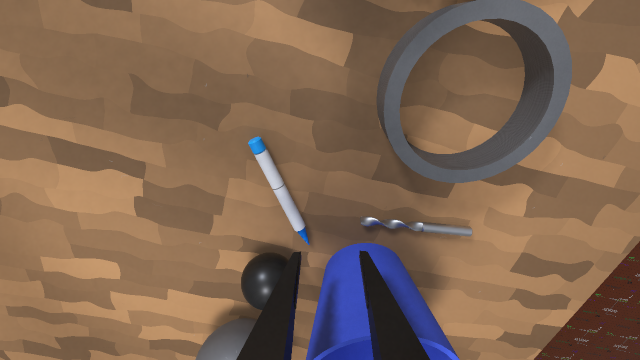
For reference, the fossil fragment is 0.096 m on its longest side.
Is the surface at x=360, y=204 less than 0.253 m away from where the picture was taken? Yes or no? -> Yes
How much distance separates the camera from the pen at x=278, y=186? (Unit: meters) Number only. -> 0.193
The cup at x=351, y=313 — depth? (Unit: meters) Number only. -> 0.161
